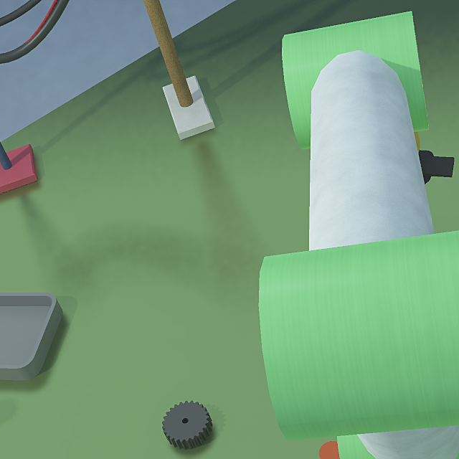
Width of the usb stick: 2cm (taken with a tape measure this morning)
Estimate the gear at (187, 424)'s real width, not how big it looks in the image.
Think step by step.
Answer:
Depth ≈ 107.5 cm
Edge pixels: (166, 435), (209, 414)
Apparent span = √((209 - 166)² + (435 - 414)²) = 48 px
Focal length ≈ 1050 px
Real span = depth × apparent span / focal length = 107.5 × 48 / 1050 = 4.9 cm
